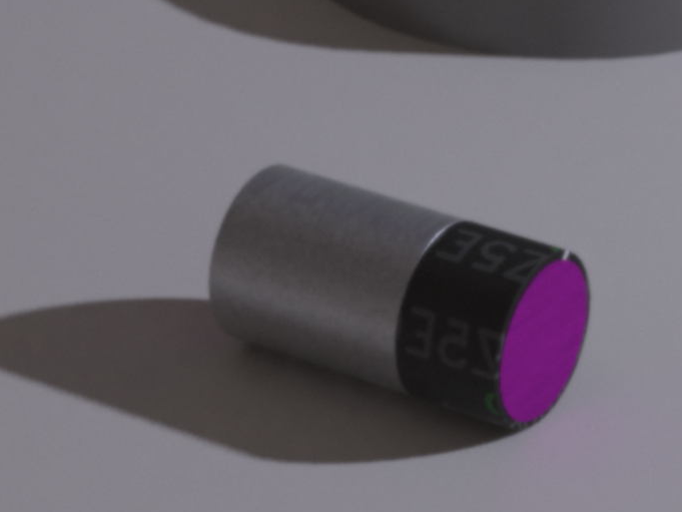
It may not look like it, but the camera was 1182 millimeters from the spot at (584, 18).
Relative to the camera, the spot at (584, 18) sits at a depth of 1182 millimeters.
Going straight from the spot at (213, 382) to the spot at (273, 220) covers 43 millimeters.
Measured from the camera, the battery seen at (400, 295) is 982 millimeters away.
